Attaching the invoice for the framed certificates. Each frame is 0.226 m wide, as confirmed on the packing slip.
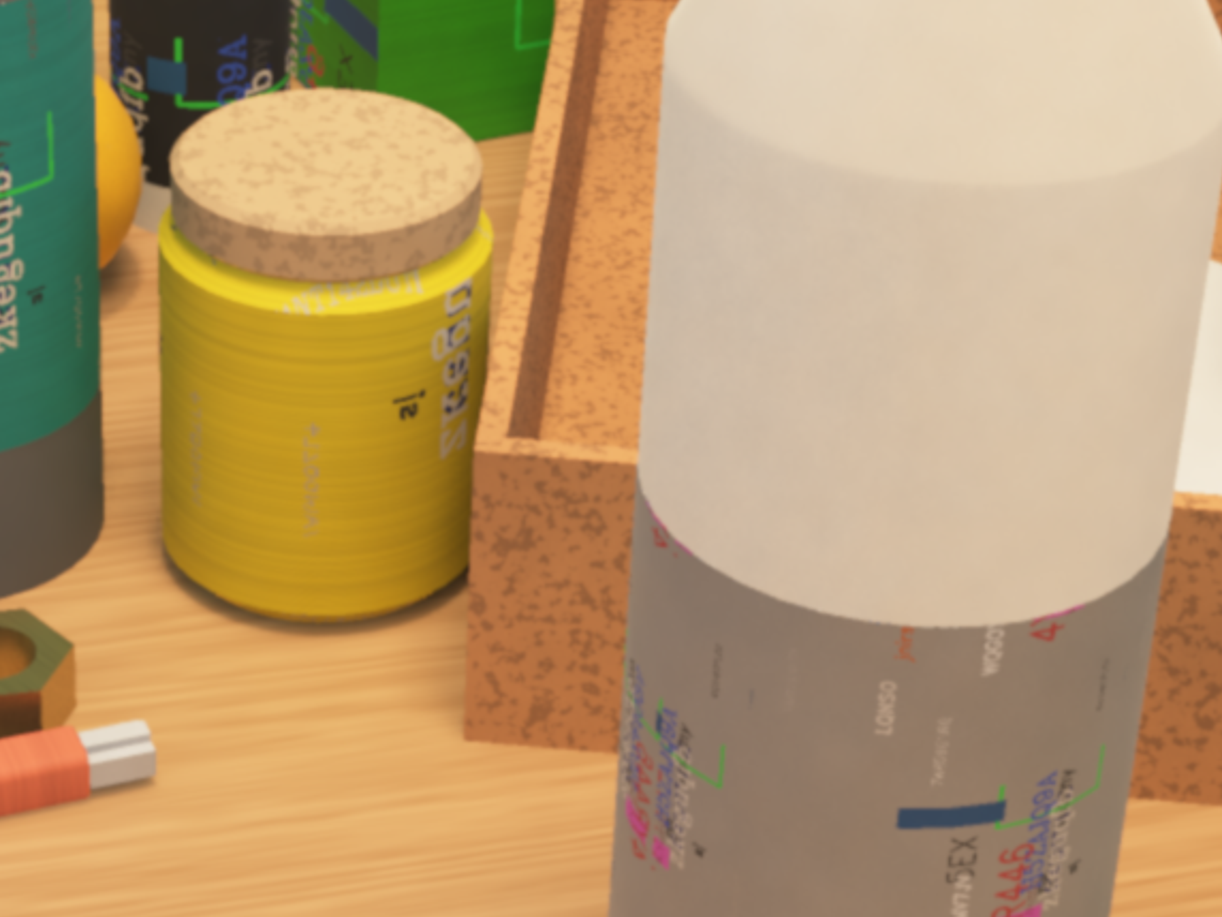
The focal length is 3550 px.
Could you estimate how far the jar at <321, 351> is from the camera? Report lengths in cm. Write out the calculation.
Actual size ~ 7.4 cm
Edges: (161, 355), (488, 355)
Size in the image = 488 - 161 = 327 px
Depth = focal length * actual size / size in the image = 3550 * 7.4 / 327 = 80.3 cm
